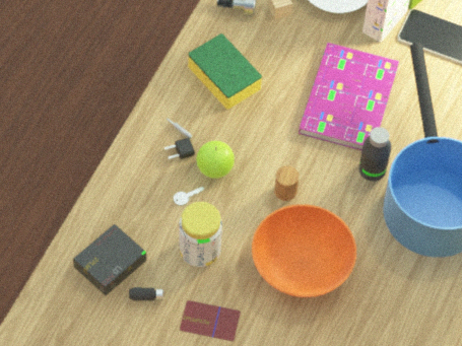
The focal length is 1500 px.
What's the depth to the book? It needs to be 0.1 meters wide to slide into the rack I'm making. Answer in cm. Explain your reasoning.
True size: about 12.6 cm
Endpoints: (313, 86), (385, 108)
Size in the image = sqrt((385 - 313)^2 + (108 - 86)^2) = 75 px
Distance = focal length * true size / size in the image = 1500 * 12.6 / 75 = 252.0 cm
